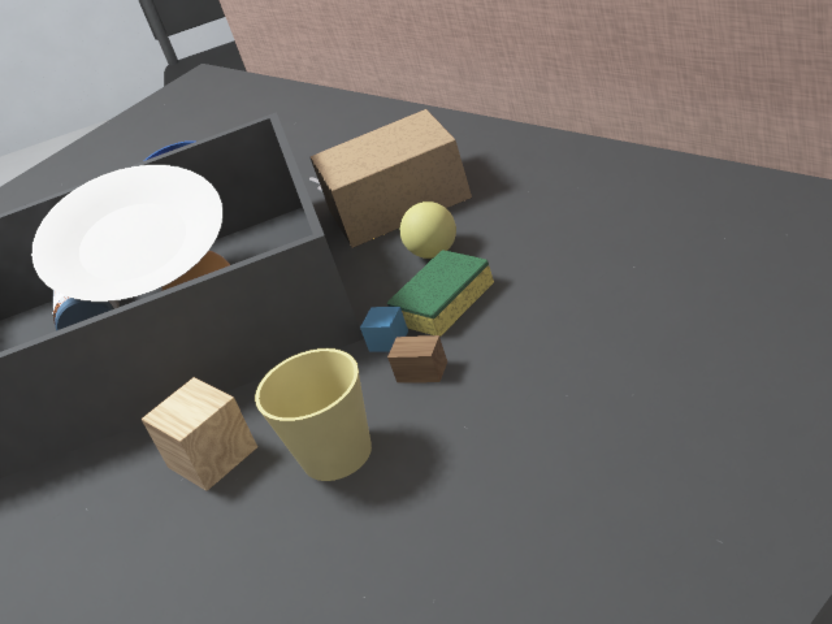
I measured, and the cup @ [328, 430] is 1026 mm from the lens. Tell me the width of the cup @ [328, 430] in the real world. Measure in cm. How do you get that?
Depth = 102.6 cm (your figure)
Edge pixels: (284, 441), (360, 385)
Size in the image = √((360 − 284)² + (441 − 385)²) = 94 px
Focal length ≈ 1130 px
Actual size = depth × size in the image ÷ focal length = 102.6 × 94 ÷ 1130 = 8.5 cm
